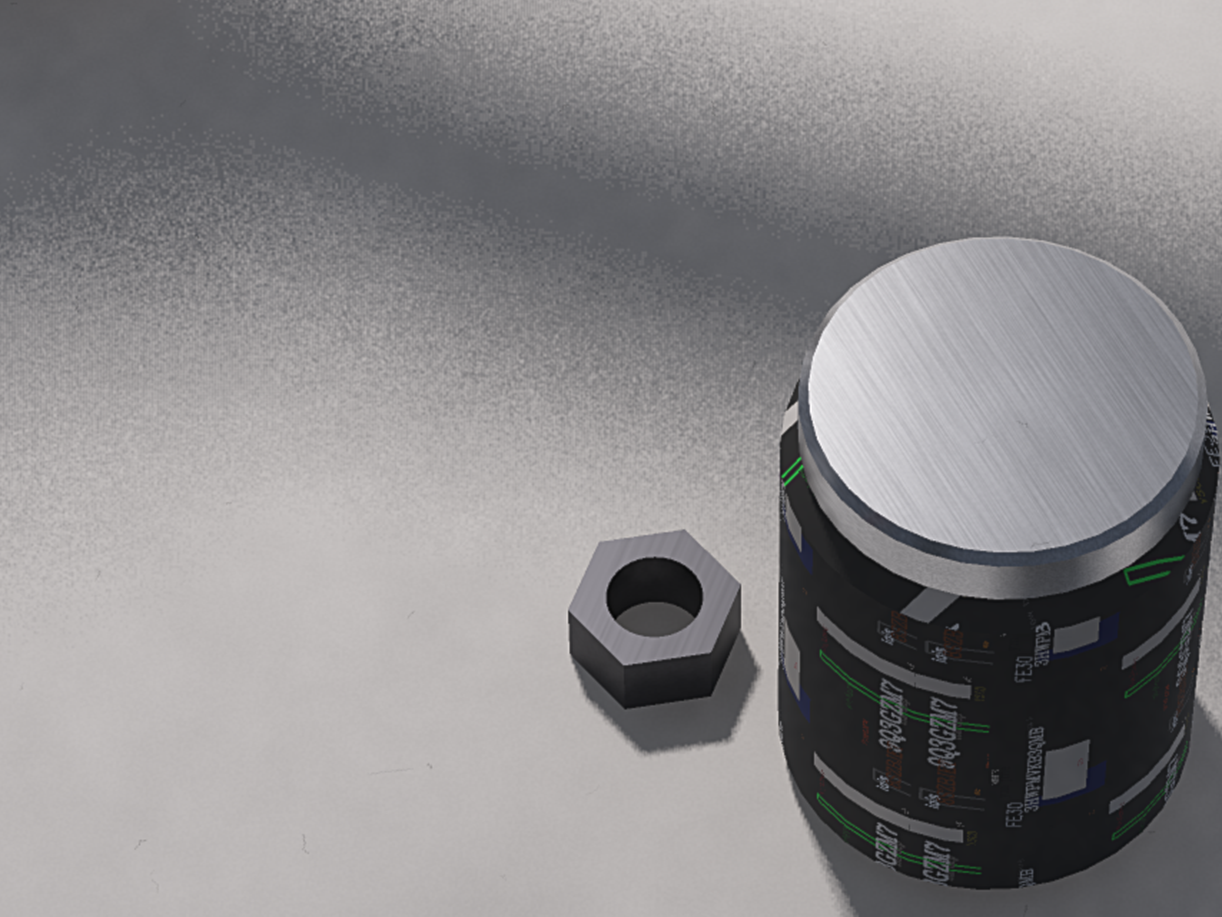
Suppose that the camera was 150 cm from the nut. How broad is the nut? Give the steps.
Depth = 150.0 cm, as given
Edge pixels: (568, 631), (739, 607)
Span in the image = sqrt((739 - 568)**2 + (631 - 607)**2) = 173 px
Focal length ~ 6170 px
Physical span = depth * span in the image / focal length = 150.0 * 173 / 6170 = 4.2 cm
